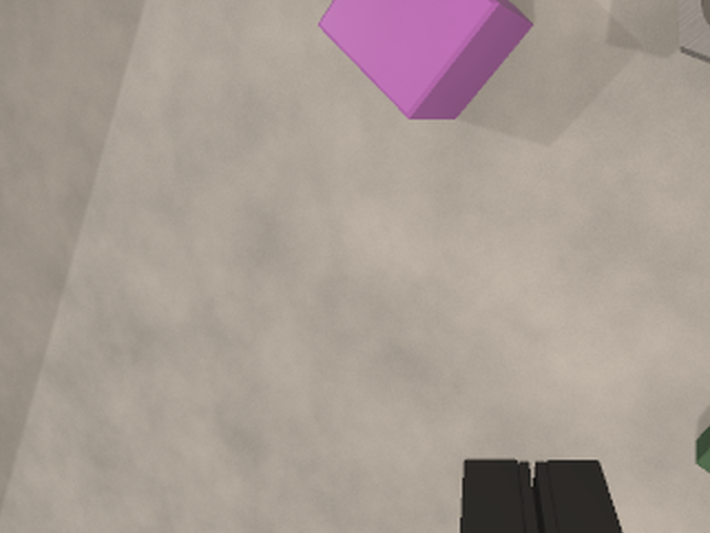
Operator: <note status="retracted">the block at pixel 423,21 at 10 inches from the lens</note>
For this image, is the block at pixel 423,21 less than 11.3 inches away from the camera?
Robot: yes
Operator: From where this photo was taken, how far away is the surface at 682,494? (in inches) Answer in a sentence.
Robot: Along the camera's viewing axis, the surface at 682,494 is 8.8 inches out.
